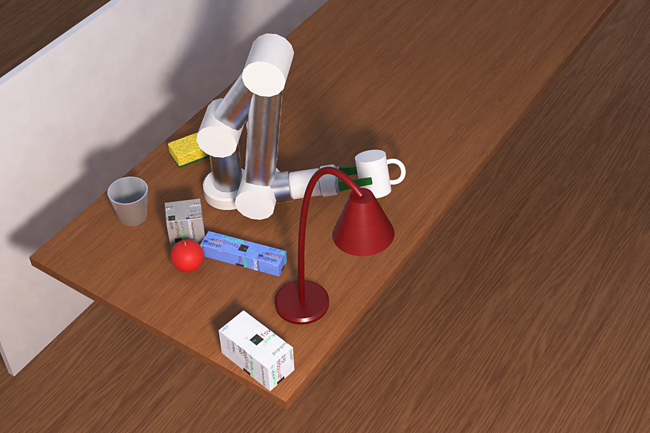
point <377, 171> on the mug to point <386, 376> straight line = 0.7 m
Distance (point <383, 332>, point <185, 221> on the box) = 0.8 m
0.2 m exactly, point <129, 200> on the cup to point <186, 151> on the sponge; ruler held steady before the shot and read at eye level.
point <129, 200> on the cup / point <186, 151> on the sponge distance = 0.2 m
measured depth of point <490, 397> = 2.8 m
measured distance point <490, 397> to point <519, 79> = 0.9 m
